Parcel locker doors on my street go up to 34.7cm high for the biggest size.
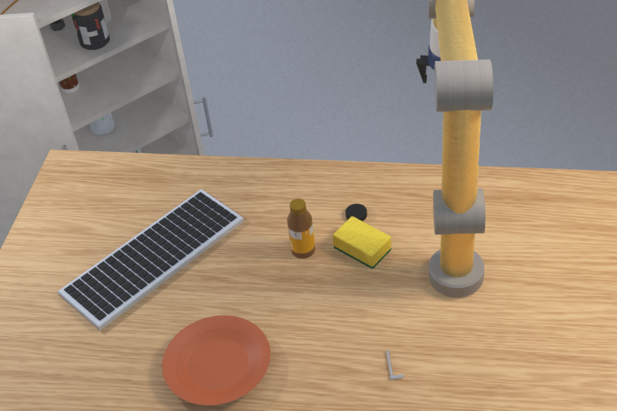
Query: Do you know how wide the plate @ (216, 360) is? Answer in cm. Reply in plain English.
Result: Probably around 19 cm.
